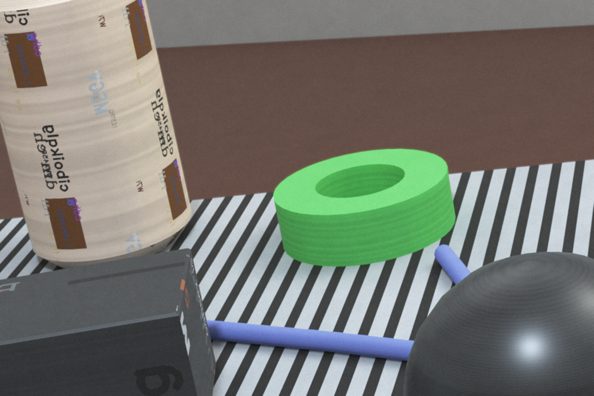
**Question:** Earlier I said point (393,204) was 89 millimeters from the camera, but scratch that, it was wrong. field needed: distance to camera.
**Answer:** About 568 millimeters

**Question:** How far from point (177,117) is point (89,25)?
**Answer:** About 2832 millimeters

